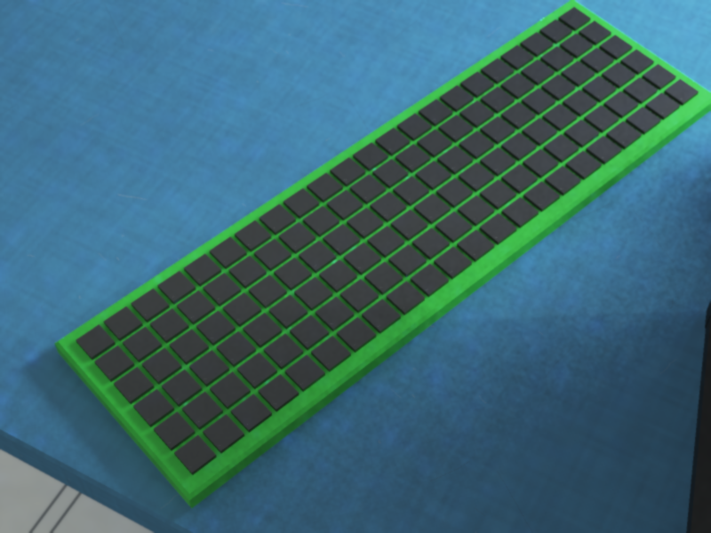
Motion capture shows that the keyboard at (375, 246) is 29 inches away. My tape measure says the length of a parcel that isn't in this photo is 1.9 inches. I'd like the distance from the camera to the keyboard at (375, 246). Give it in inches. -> 29 inches
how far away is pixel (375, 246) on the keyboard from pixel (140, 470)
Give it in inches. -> about 7.8 inches
